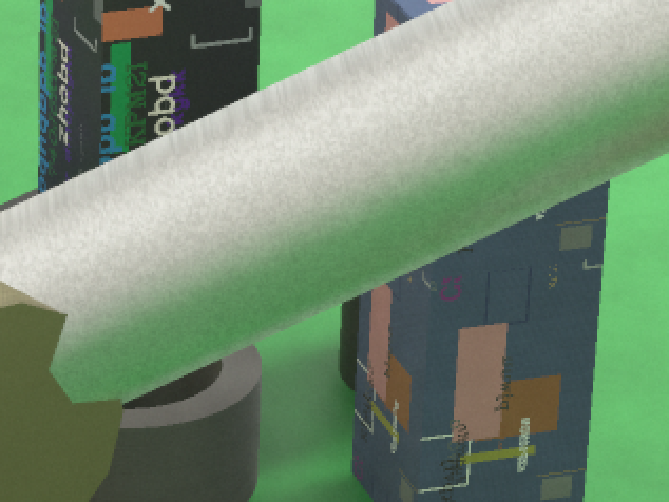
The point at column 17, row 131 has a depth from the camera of 164.8cm.
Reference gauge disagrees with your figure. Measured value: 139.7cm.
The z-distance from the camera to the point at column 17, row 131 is 139.7cm.
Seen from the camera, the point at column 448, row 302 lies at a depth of 107.4cm.
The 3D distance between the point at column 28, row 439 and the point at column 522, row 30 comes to 17.3cm.
